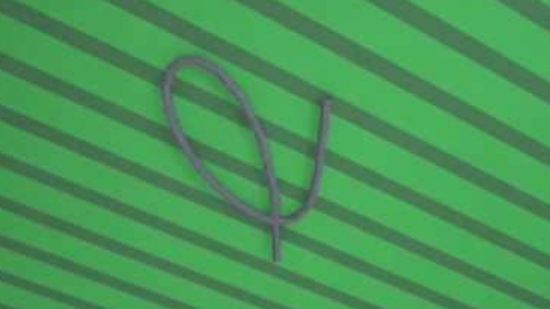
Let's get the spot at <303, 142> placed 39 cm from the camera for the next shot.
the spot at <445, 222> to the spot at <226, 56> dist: 21 cm
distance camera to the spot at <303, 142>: 31 cm
